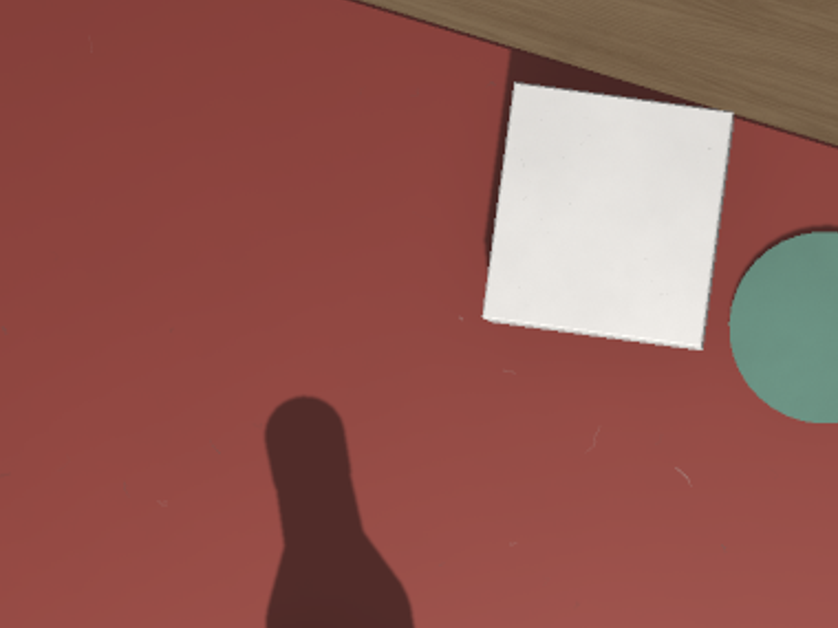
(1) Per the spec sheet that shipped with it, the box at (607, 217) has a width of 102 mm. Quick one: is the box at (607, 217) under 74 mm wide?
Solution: no
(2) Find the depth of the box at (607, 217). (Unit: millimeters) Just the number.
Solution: 1171
